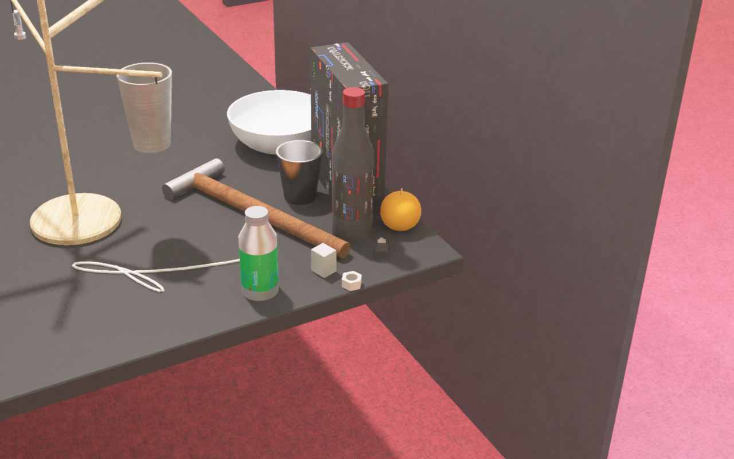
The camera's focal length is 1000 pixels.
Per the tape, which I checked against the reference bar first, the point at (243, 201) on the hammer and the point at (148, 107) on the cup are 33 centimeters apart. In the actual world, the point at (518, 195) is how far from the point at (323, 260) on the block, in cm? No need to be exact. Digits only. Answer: 89
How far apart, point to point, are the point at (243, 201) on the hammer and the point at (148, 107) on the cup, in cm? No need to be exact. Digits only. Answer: 33
